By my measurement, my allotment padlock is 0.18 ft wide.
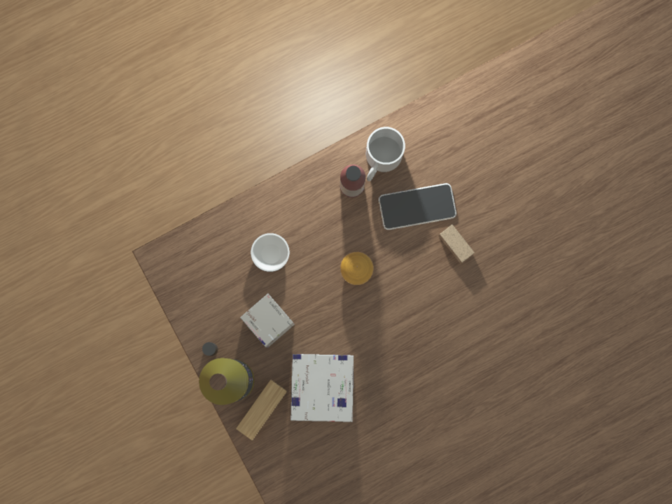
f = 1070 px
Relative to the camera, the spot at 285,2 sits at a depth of 9.7 ft.
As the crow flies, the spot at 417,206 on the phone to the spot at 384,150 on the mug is 0.5 ft.
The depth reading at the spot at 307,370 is 7.1 ft.
